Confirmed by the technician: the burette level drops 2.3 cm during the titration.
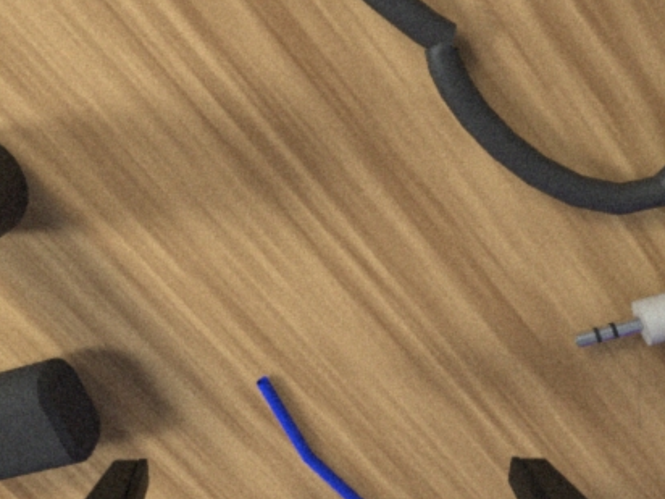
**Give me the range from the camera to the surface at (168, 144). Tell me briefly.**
13.9 cm from the camera.

